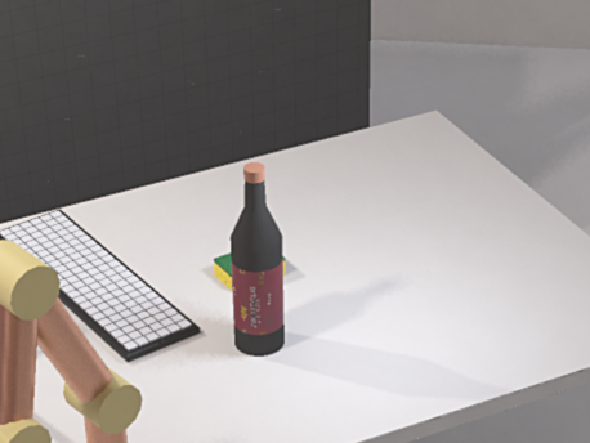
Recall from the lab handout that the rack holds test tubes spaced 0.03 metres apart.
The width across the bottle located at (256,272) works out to 0.07 metres.
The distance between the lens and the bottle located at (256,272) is 2.56 metres.
